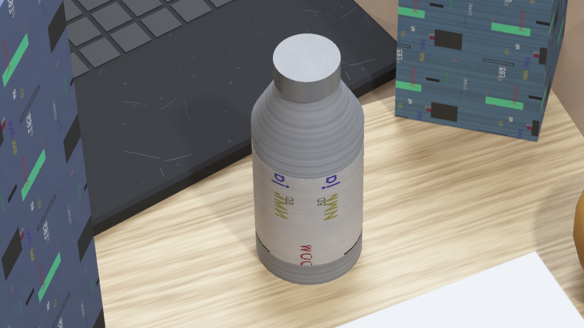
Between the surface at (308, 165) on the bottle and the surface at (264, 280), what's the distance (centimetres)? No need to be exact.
9 cm
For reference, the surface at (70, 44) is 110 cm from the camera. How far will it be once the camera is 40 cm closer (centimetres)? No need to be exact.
70 cm
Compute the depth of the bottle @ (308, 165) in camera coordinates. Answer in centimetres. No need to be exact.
94 cm
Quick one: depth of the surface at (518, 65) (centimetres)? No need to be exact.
103 cm
